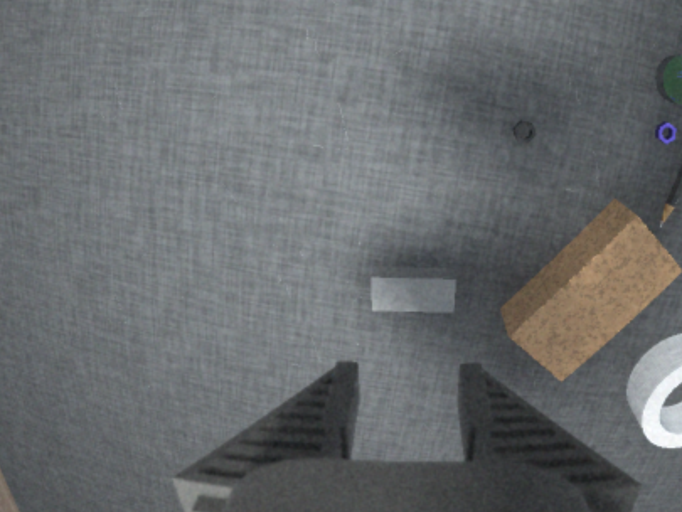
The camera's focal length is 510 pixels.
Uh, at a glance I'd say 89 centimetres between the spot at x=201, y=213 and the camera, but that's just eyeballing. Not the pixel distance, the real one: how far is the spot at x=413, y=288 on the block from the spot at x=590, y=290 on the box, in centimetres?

Approximately 14.4 cm.

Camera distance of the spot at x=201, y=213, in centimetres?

44.7 cm from the camera.

